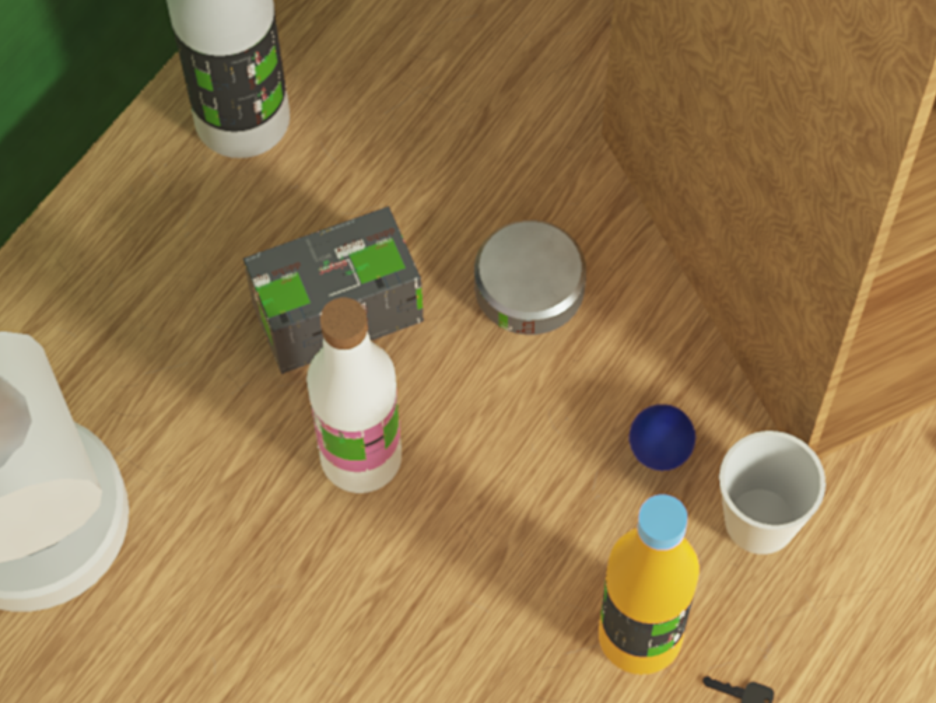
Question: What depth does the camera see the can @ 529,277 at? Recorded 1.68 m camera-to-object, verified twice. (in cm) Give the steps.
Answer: Distance = 168.0 cm (given)
There's nothing to calculate: the depth is 168.0 cm.
